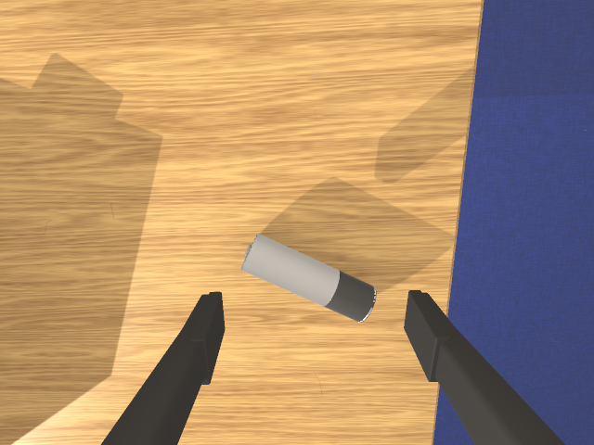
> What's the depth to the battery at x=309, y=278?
Roughly 17.5cm.
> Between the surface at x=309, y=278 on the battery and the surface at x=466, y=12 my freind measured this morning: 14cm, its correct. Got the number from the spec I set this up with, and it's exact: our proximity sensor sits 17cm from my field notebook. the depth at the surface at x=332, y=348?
Roughly 21.4cm.
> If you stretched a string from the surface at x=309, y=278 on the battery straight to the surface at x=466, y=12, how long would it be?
14cm.
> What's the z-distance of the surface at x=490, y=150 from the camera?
Roughly 108.4cm.
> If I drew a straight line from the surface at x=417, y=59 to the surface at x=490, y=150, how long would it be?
Roughly 108.5cm.
